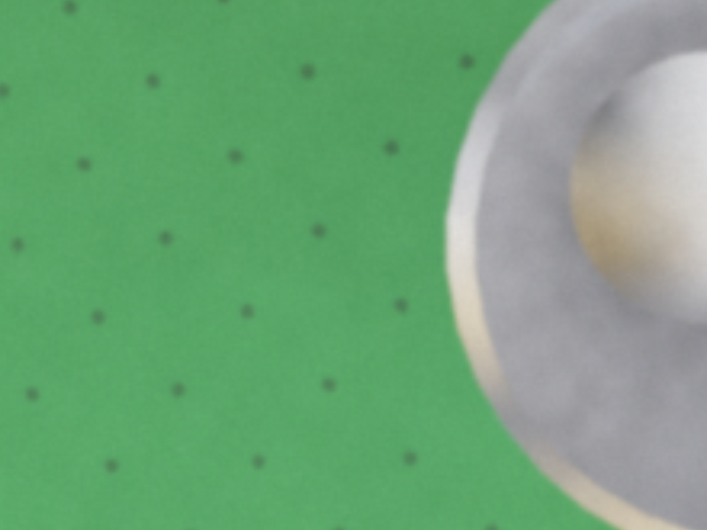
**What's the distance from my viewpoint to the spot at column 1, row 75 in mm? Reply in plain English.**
Approximately 254 millimeters.

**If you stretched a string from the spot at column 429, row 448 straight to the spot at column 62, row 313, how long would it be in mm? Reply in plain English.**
It comes to 74 millimeters.

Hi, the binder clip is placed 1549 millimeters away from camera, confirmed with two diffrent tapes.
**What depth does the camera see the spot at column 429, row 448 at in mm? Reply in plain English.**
Somewhere near 251 millimeters.

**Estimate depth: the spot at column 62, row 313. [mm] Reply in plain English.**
Looks like 258 millimeters.

